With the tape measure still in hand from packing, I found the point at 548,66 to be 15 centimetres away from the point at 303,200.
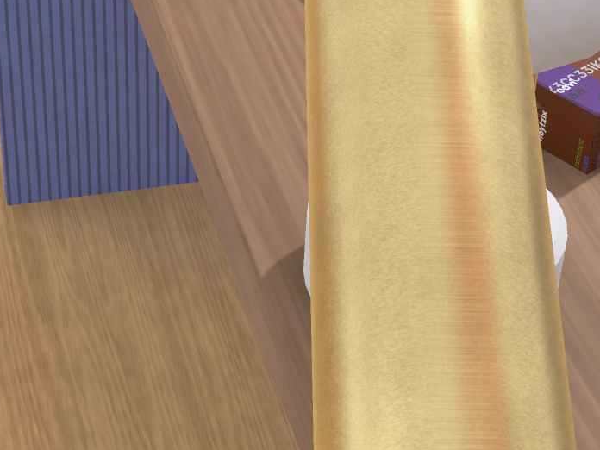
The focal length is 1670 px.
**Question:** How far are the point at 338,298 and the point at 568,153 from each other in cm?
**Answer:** 36.4

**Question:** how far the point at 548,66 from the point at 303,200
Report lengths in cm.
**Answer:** 15

